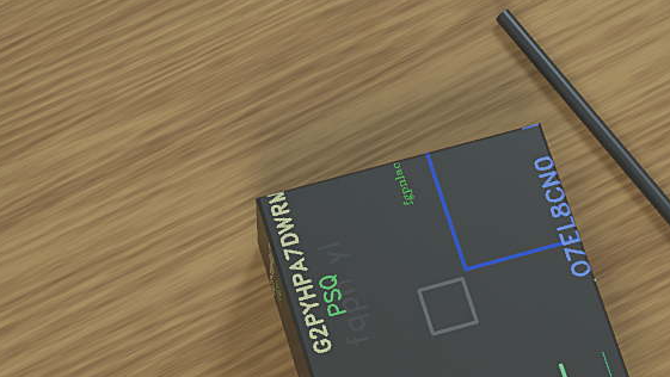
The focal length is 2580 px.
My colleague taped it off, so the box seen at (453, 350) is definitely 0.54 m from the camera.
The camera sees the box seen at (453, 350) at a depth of 0.54 m.
